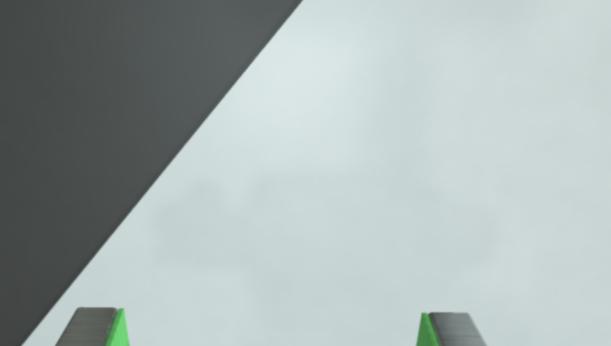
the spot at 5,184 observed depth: 27 cm
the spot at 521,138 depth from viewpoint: 27 cm
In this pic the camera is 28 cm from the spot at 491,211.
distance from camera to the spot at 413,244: 29 cm
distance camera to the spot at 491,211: 28 cm
